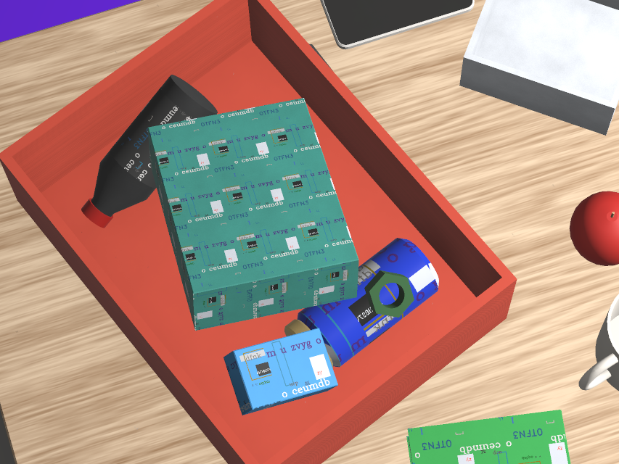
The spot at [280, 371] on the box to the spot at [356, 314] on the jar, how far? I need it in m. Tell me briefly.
They're about 0.1 m apart.
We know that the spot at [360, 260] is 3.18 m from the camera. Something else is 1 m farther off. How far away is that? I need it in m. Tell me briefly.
That would be 4.18 m.
